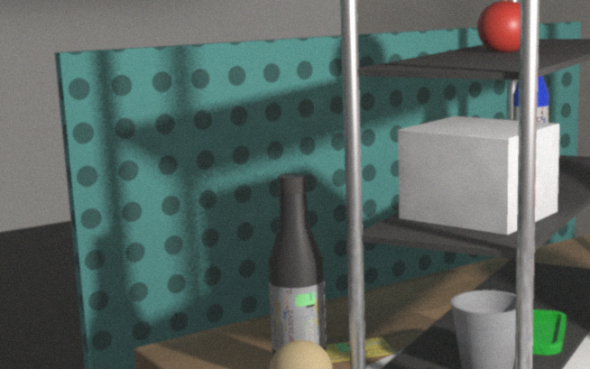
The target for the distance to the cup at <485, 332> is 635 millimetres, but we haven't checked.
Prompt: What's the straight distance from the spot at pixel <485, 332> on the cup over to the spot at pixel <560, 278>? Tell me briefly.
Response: 394 millimetres

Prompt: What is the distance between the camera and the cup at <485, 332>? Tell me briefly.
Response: About 978 millimetres.

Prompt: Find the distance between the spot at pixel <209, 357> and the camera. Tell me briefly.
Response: Roughly 1116 millimetres.

